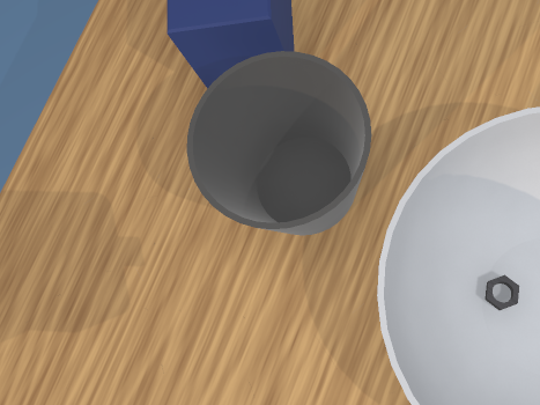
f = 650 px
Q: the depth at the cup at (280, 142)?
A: About 15.7 inches.
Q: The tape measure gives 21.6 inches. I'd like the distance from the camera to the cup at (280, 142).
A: The stated value is 21.6 inches.
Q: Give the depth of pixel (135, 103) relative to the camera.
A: It's 23.4 inches away.
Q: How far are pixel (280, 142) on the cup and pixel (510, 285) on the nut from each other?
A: I get 8.4 inches.
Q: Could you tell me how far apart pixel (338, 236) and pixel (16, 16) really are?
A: 60.4 inches
